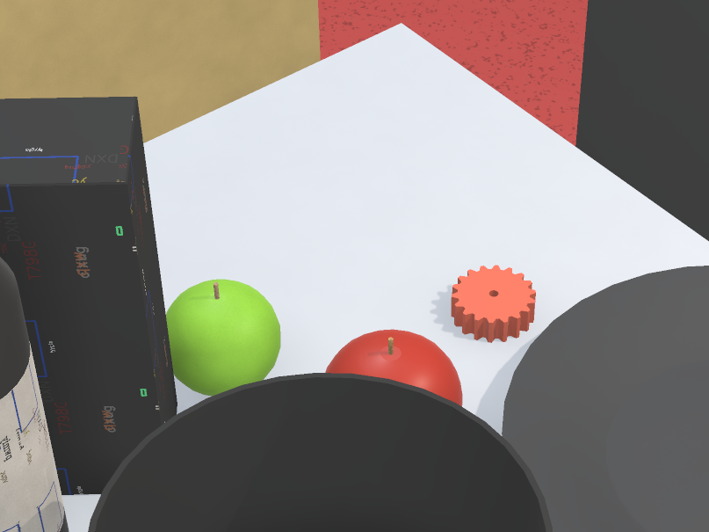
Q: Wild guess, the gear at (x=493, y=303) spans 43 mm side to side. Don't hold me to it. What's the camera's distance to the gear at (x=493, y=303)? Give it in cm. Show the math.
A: Real size: about 4.7 cm
Endpoints: (452, 301), (534, 306)
Size in the image = sqrt((534 - 452)^2 + (306 - 301)^2) = 82 px
Focal length: about 1790 px
Depth = focal length * real size / size in the image = 1790 * 4.7 / 82 = 102.6 cm
